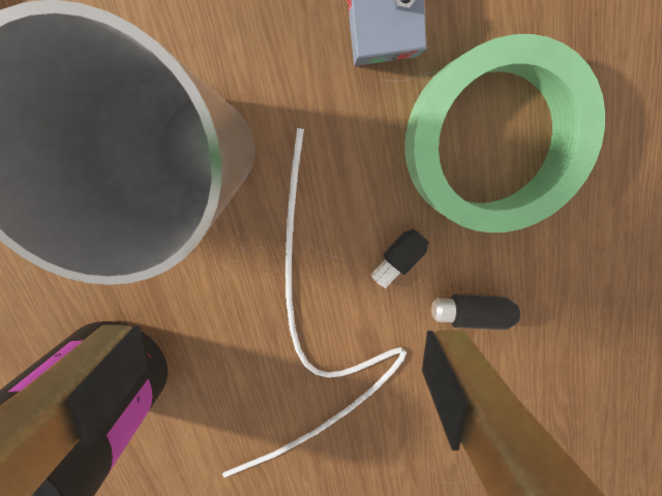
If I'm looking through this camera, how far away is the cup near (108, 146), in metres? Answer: 0.162 m
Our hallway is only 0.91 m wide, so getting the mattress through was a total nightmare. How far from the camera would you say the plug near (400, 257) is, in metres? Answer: 0.22 m
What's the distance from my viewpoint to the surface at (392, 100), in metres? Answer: 0.204 m
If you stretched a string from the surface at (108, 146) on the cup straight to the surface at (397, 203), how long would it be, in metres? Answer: 0.159 m
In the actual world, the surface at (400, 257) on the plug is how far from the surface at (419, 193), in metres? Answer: 0.042 m
